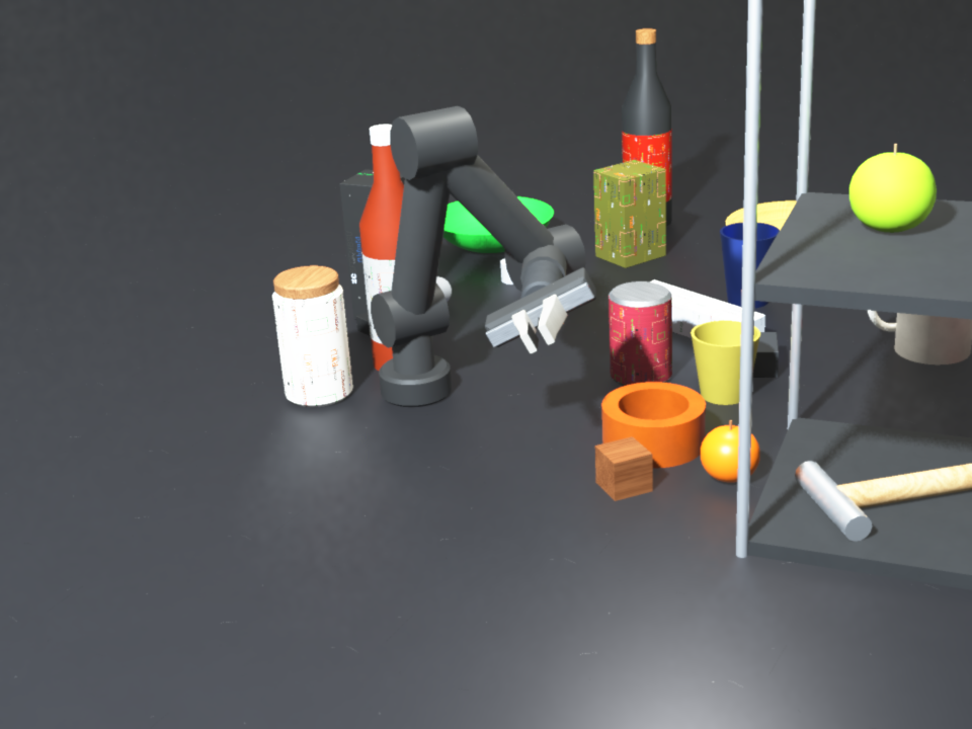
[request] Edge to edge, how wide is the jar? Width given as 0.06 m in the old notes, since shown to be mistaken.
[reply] 0.08 m
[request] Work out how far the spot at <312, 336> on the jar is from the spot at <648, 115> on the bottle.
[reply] 0.75 m
